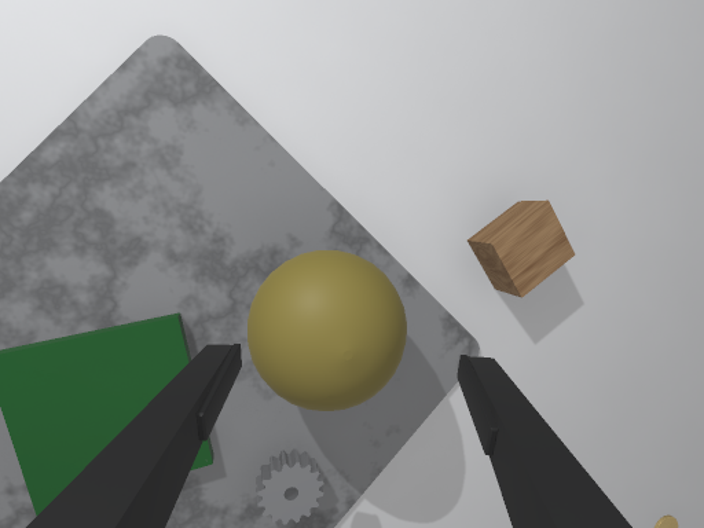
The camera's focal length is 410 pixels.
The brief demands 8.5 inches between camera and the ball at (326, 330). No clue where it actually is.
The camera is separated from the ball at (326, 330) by 5.1 inches.
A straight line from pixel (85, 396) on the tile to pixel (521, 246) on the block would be 7.9 inches long.
